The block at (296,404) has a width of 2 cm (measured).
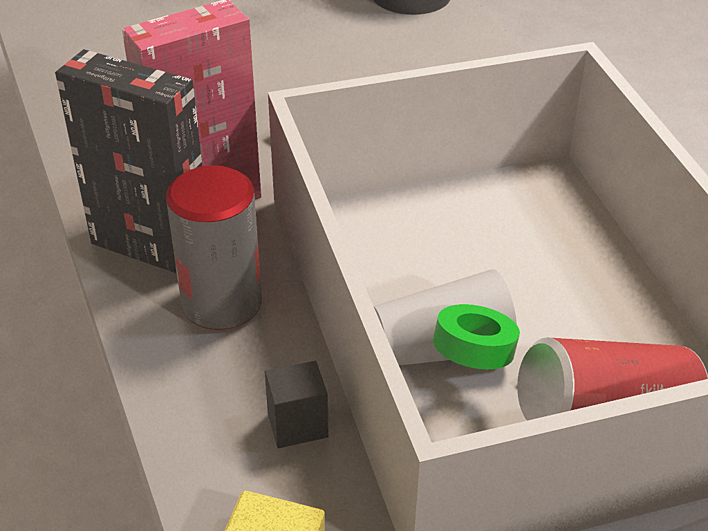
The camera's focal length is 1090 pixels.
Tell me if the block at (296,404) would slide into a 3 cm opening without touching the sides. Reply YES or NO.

YES

